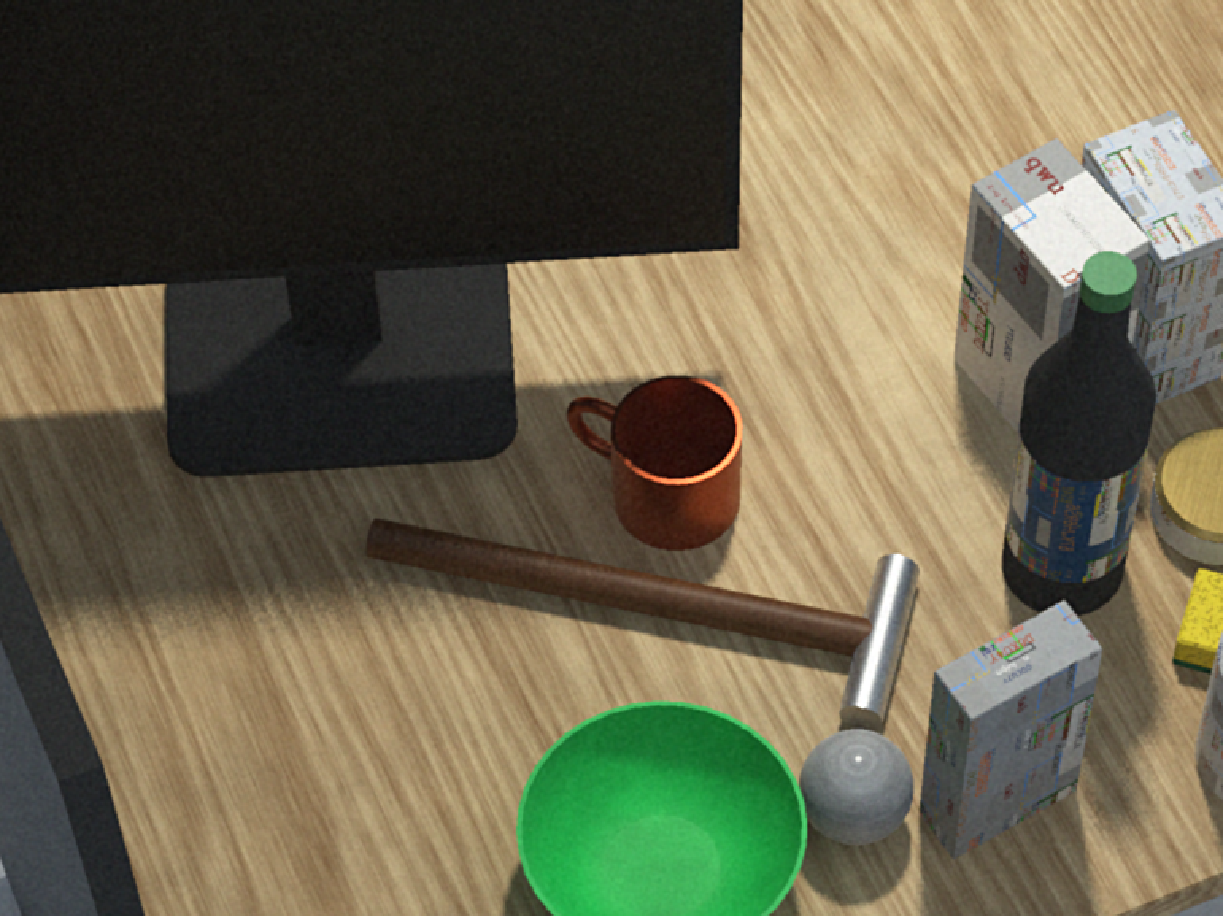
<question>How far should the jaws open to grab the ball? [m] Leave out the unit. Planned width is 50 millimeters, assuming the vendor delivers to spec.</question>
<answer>0.06</answer>
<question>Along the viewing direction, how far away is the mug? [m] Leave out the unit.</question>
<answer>2.36</answer>
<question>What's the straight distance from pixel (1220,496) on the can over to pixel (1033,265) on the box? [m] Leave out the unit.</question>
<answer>0.2</answer>
